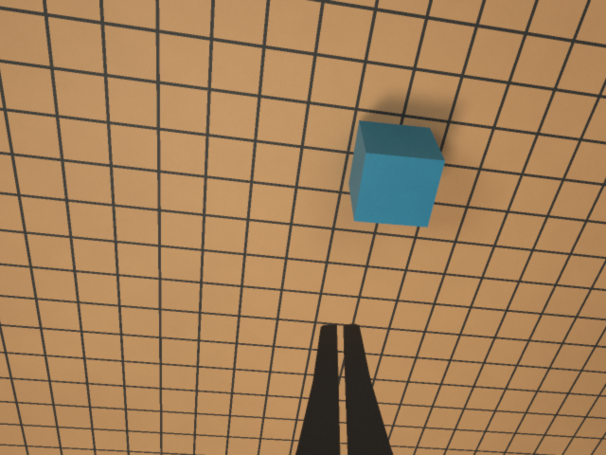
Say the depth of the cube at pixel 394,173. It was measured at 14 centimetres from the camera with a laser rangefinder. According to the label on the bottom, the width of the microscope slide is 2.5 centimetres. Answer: 14 centimetres
